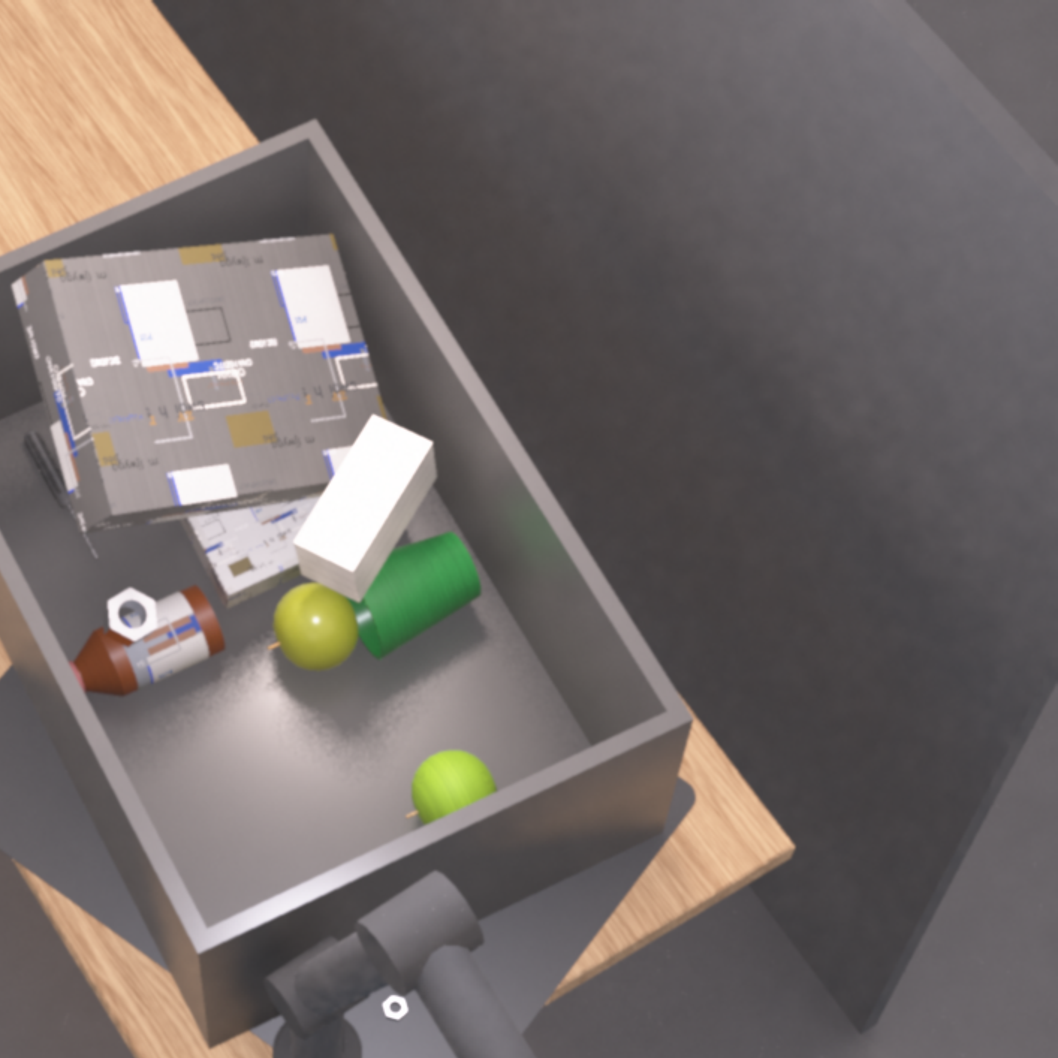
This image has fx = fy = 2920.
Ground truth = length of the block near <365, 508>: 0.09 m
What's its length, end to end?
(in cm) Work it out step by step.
Real span = 9.0 cm (from the question)
Answer: 9.0 cm
